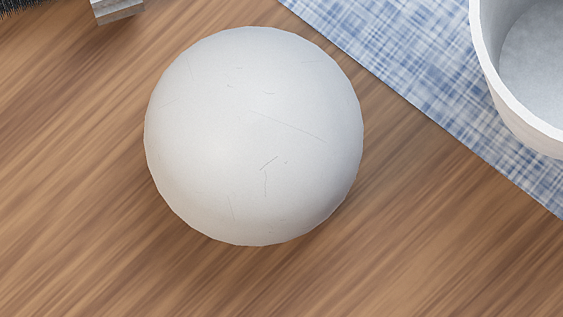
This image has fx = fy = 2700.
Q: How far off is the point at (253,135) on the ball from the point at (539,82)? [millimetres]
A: roughly 111mm
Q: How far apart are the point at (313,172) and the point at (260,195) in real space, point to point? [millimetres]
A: roughly 17mm
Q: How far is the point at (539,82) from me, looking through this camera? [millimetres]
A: roughly 849mm
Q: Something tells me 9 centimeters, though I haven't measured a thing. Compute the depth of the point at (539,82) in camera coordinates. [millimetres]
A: roughly 849mm
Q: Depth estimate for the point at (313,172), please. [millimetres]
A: roughly 792mm
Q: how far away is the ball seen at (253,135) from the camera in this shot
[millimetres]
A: roughly 785mm
